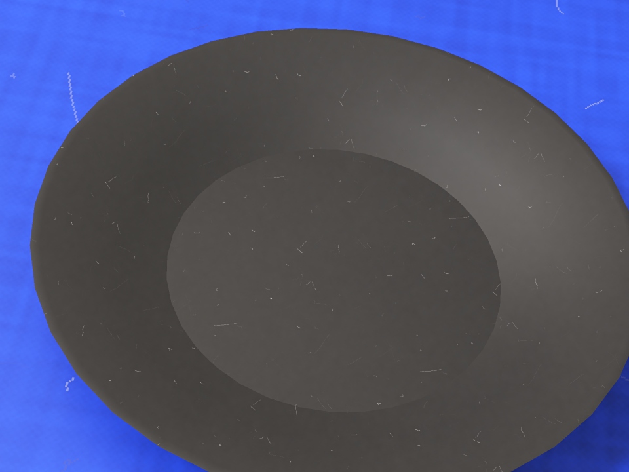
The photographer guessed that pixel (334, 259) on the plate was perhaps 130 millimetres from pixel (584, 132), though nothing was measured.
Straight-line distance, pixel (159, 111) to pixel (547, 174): 138 millimetres.
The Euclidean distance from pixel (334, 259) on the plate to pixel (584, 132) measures 121 millimetres.
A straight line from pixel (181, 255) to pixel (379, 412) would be 87 millimetres long.
